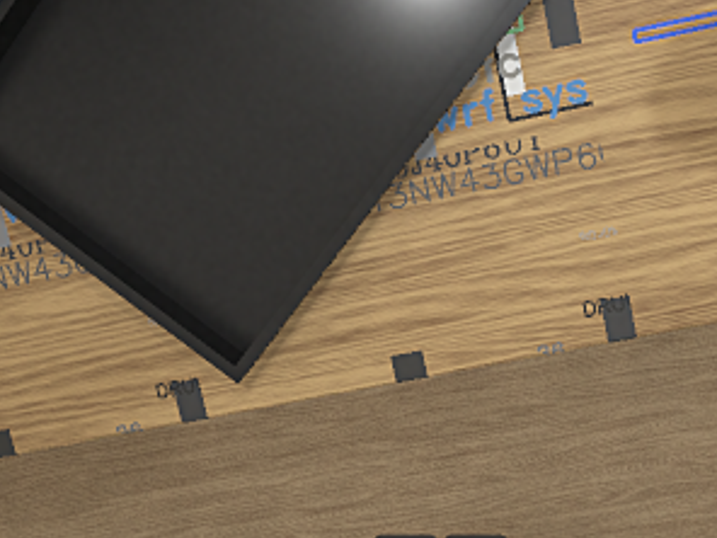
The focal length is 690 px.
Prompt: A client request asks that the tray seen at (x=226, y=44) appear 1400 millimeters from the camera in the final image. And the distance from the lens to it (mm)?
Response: approximately 329 millimeters

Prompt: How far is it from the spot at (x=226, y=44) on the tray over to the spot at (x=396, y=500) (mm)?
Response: approximately 993 millimeters

